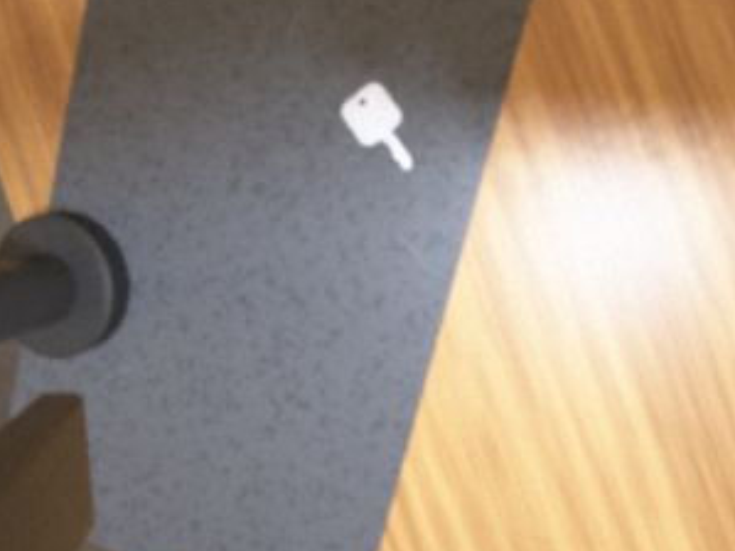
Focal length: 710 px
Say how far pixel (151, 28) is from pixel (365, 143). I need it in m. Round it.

0.15 m

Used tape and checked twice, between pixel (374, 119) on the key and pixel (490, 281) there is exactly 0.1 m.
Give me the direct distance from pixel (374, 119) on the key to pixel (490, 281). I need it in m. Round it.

0.1 m

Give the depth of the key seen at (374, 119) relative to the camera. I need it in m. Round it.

0.35 m

